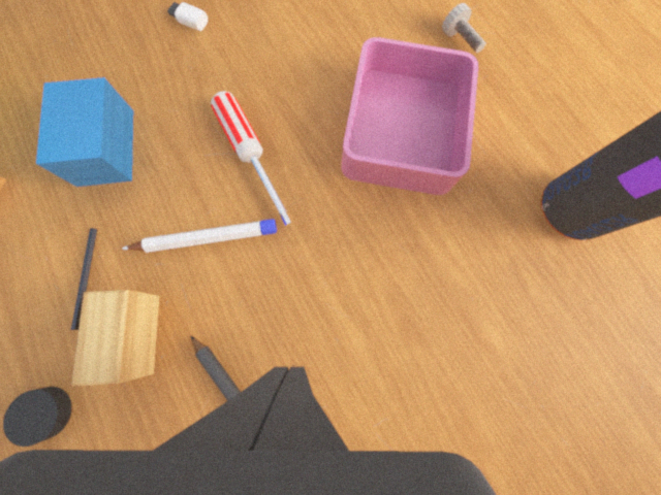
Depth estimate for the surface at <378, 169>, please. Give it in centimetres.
The range from the camera to the surface at <378, 169> is 23.1 cm.
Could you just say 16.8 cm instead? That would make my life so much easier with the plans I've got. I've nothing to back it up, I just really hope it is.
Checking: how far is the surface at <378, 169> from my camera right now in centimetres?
In camera coordinates, the surface at <378, 169> has a depth of 23.1 cm.
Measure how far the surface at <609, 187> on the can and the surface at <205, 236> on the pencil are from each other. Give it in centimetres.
The straight-line distance between the surface at <609, 187> on the can and the surface at <205, 236> on the pencil is 25.9 cm.
